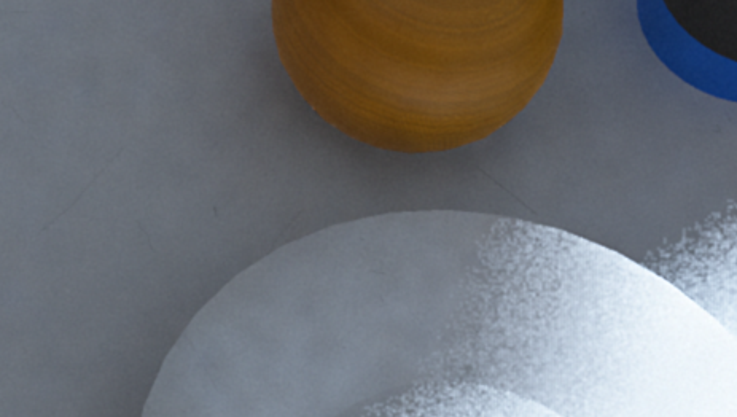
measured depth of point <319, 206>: 70.8 centimetres
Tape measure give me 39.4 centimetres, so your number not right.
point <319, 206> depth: 39.4 centimetres
